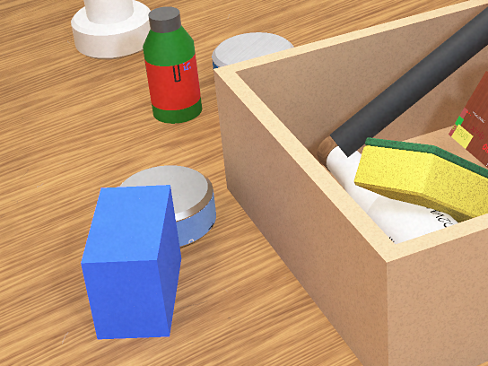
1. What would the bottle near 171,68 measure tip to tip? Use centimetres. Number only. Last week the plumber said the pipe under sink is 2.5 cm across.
11.2
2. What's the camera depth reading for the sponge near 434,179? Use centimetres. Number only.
79.4
